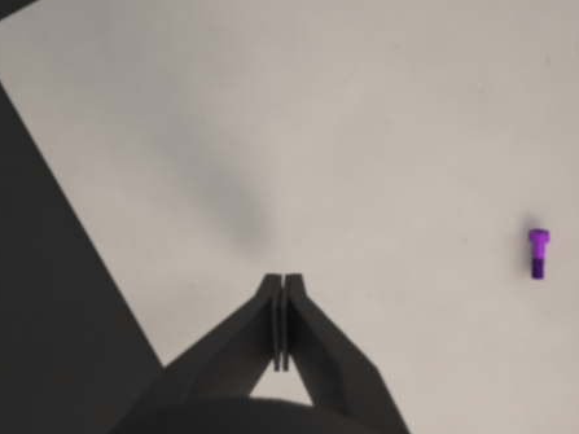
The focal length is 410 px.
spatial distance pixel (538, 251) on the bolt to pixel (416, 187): 2.3 inches
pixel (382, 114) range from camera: 6.5 inches
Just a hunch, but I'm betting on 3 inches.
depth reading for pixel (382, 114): 6.5 inches
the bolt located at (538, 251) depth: 6.6 inches
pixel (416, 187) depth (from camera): 6.7 inches
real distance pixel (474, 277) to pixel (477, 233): 0.8 inches
